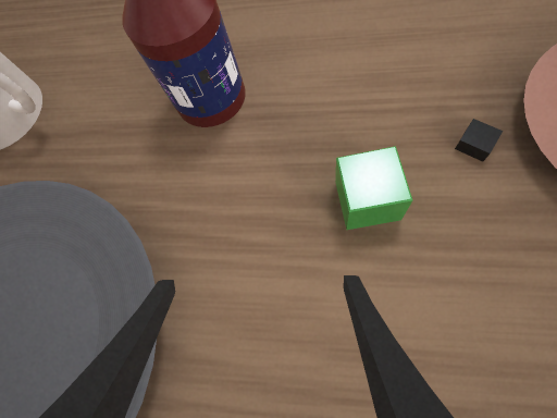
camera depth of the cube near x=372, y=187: 23.1 cm
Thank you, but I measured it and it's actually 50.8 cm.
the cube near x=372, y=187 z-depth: 50.8 cm
